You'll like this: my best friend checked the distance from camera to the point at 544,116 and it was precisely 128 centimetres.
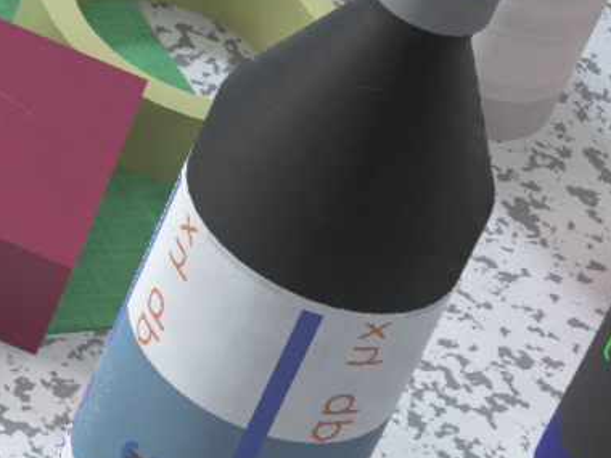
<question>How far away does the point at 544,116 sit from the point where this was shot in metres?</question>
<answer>1.28 m</answer>
